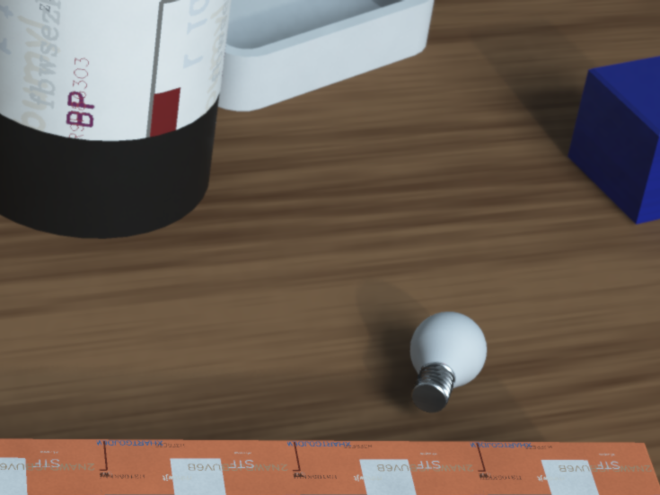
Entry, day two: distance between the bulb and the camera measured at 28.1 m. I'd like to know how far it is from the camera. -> I think there's been a mix-up: it looks like 28.1 inches, not 28.1 m.
